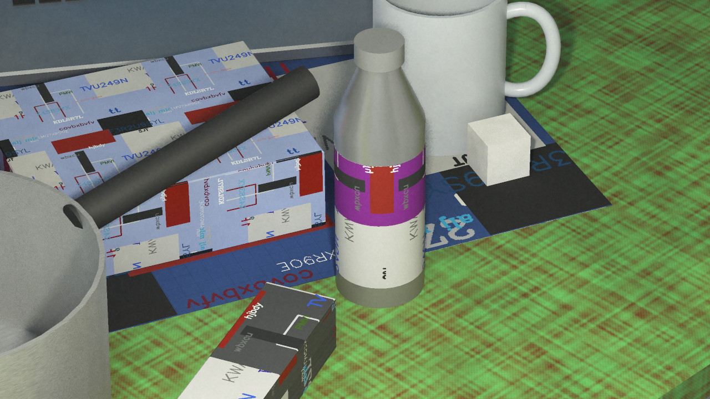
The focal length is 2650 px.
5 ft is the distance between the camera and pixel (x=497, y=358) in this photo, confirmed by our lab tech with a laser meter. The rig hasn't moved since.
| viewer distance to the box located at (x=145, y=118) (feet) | 5 |
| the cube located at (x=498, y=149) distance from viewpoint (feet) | 5 |
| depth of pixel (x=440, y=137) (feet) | 6 |
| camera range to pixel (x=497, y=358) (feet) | 5 |
